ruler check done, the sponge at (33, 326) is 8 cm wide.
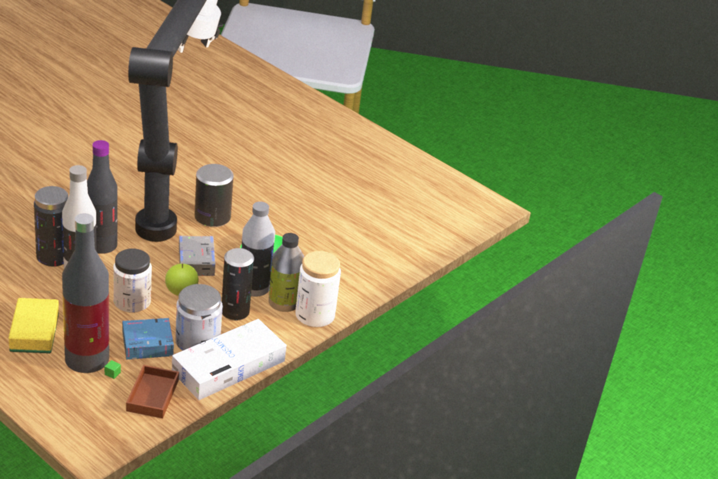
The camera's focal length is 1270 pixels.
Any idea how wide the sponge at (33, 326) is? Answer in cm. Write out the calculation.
True span = 8.0 cm (your figure)
No estimate is needed, so the answer is 8.0 cm.
